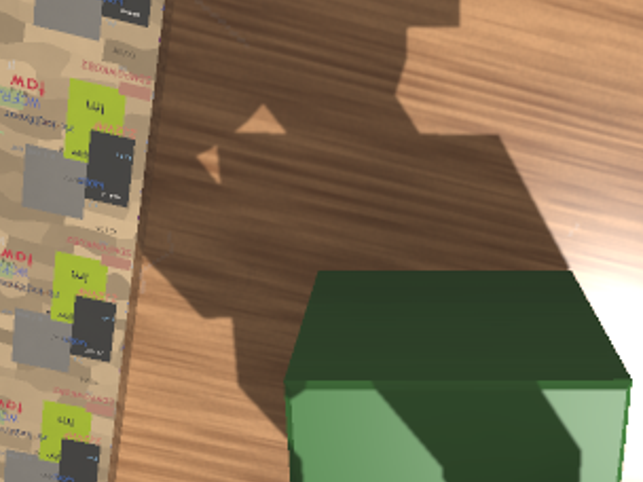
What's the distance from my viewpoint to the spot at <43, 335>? 0.91m
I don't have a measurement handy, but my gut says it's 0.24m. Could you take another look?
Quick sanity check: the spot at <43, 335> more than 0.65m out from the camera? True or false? true
